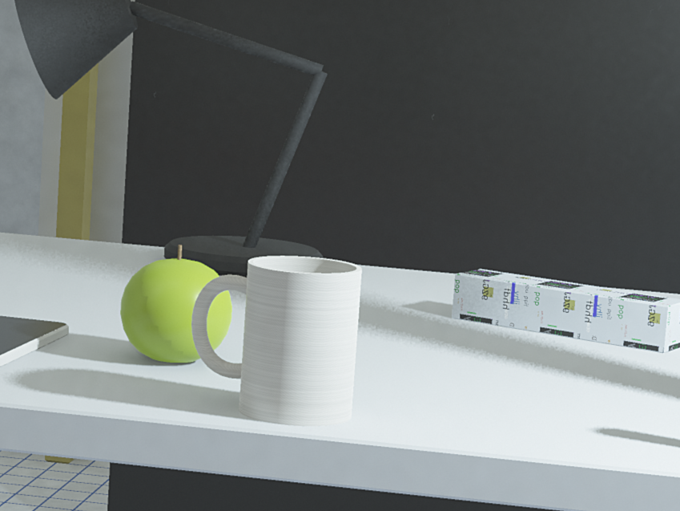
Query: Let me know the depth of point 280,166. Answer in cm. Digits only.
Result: 191
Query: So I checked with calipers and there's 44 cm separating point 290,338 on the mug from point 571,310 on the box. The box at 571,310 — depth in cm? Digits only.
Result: 166
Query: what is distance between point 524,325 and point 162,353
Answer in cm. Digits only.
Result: 37
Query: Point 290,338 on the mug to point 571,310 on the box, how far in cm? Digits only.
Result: 44
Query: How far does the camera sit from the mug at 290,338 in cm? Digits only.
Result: 128
